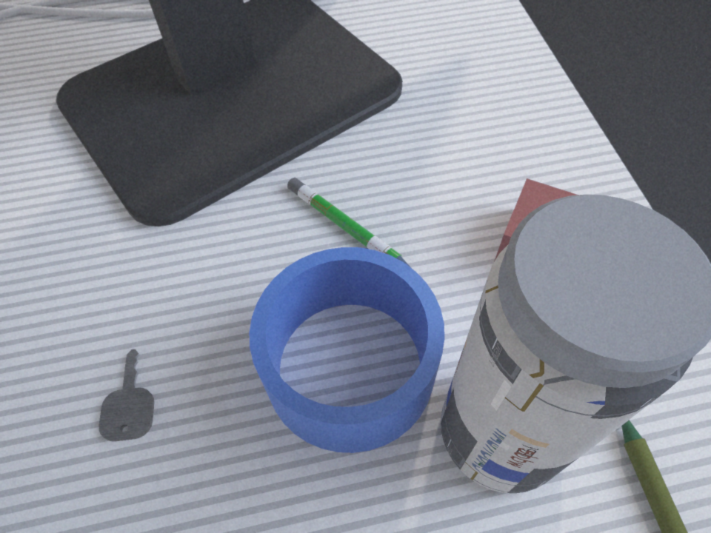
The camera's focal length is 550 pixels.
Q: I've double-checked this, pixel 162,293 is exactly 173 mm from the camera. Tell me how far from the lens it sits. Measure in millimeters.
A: It's 173 mm, as stated.
